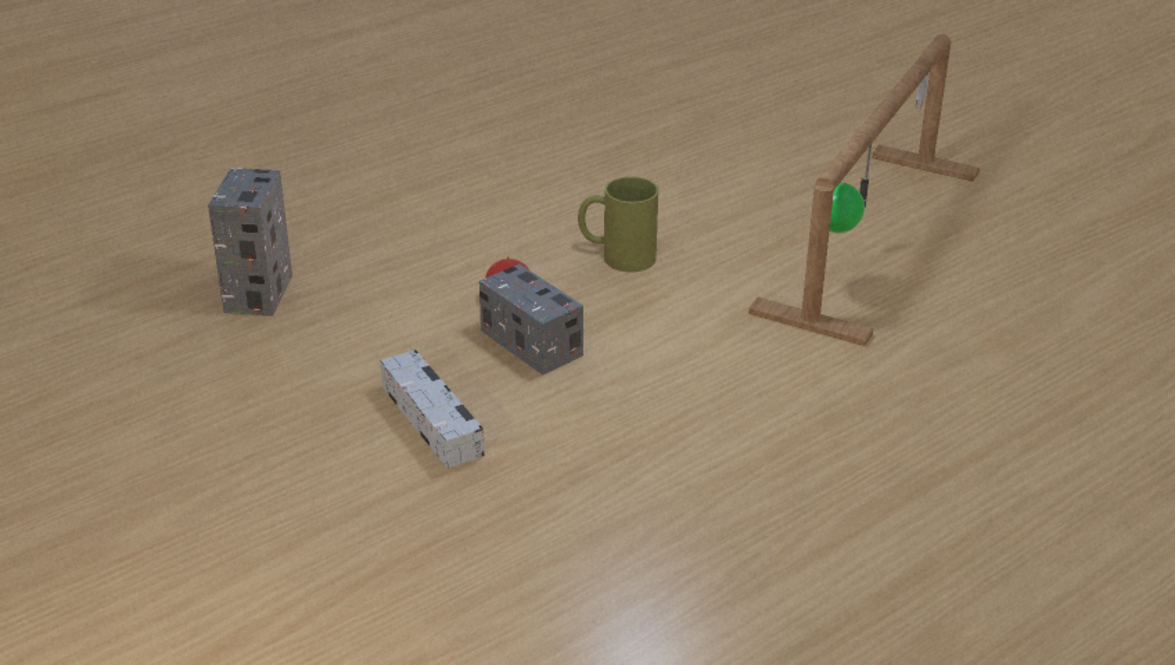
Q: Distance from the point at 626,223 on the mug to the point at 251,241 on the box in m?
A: 0.49
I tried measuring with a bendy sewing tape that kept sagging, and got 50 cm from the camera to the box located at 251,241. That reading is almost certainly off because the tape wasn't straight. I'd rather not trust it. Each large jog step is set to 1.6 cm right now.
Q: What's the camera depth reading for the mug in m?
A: 2.1
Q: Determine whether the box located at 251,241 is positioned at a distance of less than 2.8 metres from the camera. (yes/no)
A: Yes
